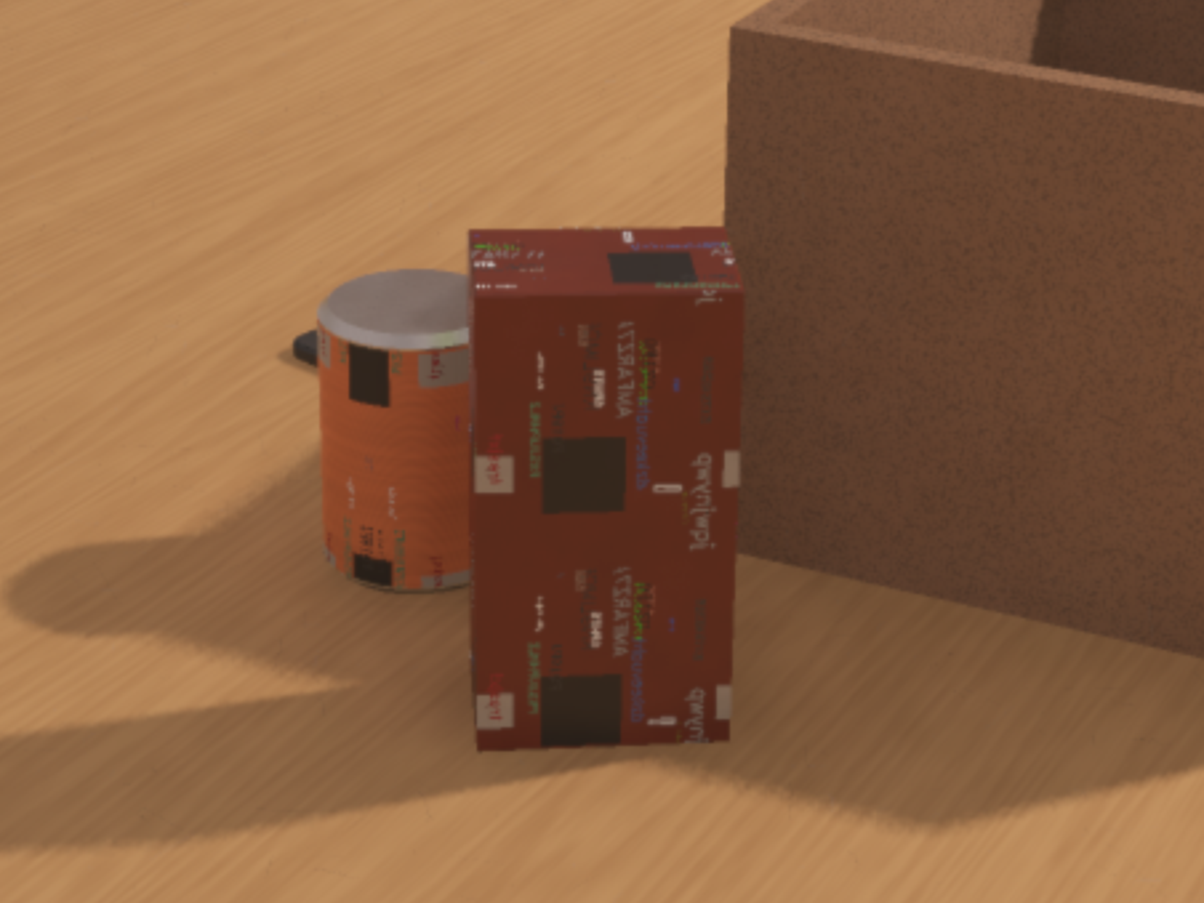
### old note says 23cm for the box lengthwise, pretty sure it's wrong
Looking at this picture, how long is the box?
18.4cm

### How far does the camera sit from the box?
103.6cm

